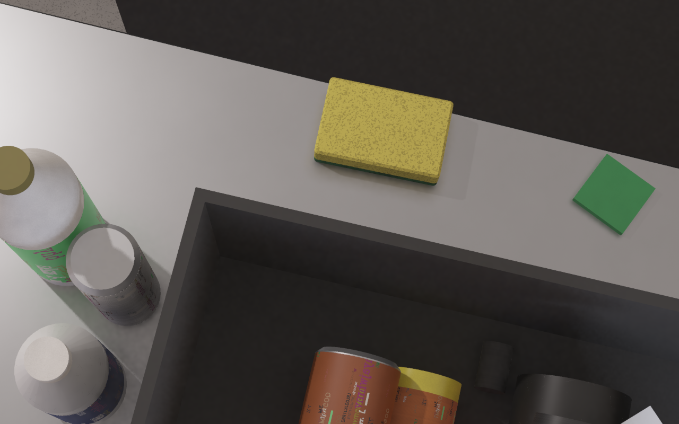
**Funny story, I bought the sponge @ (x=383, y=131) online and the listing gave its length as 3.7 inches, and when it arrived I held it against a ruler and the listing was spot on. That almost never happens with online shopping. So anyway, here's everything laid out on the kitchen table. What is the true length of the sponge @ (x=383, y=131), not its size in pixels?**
3.7 inches

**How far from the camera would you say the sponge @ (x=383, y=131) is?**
34 inches

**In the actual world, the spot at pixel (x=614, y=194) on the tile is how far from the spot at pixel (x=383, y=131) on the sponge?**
7.1 inches

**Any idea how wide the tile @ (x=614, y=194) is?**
1.8 inches

